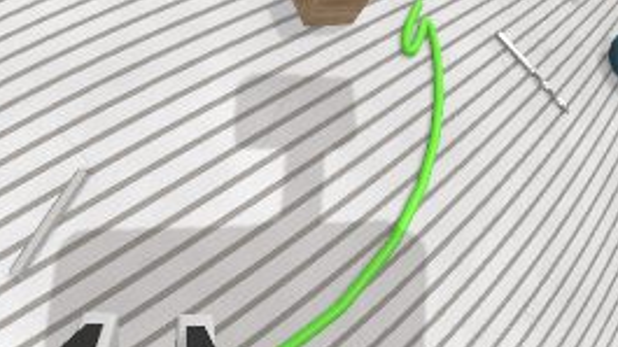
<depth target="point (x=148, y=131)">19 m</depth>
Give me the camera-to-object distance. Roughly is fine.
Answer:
I think there's been a mix-up: it looks like 19 cm, not 19 m.
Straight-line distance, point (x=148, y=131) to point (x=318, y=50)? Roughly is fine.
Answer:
10 cm.
